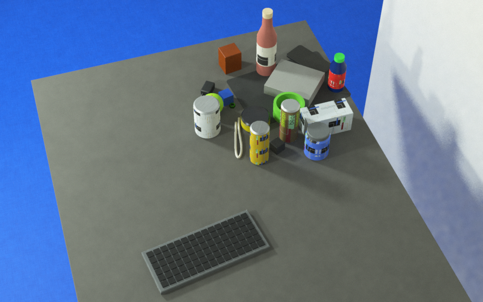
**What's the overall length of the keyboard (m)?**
0.3 m or so.

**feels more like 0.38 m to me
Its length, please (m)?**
About 0.3 m, I think.

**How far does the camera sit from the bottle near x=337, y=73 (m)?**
The depth is 2.25 m.

